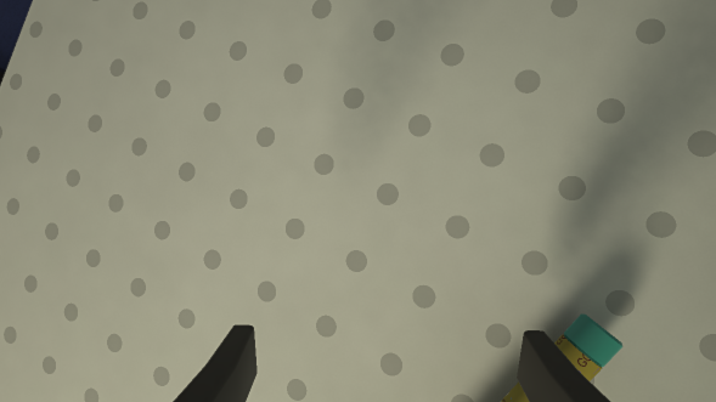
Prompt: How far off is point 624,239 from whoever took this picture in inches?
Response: 6.3 in.

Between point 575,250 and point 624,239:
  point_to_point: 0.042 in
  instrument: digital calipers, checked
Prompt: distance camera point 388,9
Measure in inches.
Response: 7.4 in.

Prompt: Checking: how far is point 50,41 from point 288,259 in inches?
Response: 8.4 in.

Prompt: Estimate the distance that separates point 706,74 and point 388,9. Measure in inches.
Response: 5.5 in.

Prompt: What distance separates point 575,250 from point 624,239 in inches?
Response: Roughly 0.8 in. The 0.042 in figure must have the wrong number or unit.

